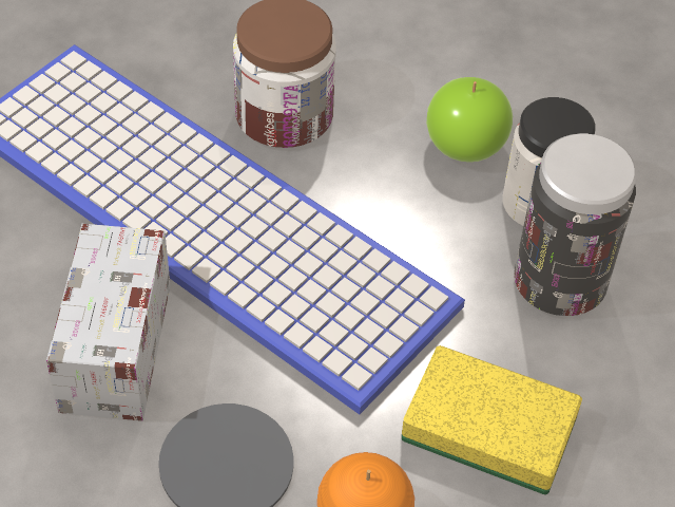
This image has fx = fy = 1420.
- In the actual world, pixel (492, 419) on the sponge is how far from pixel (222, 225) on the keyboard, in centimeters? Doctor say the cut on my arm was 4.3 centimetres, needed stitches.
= 27.5
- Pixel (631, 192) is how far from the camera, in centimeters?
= 102.6
